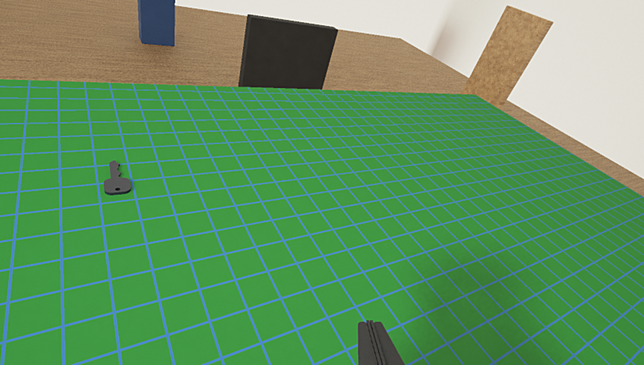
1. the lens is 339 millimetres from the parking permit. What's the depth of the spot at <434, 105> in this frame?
711 millimetres.
